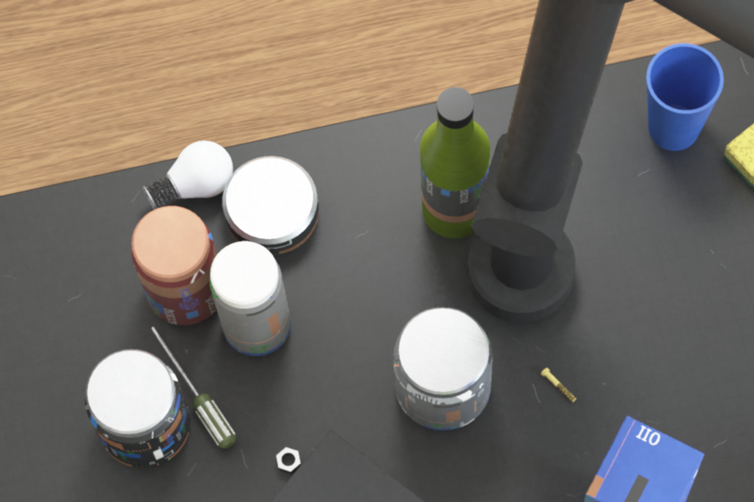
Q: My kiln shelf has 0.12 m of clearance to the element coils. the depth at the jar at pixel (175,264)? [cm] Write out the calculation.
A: True size ≈ 6.8 cm
Opposite edges: (138, 276), (216, 254)
Apparent size = √((216 - 138)² + (276 - 254)²) = 81 px
Focal length ≈ 2320 px
Depth = focal length × true size / apparent size = 2320 × 6.8 / 81 = 194.8 cm
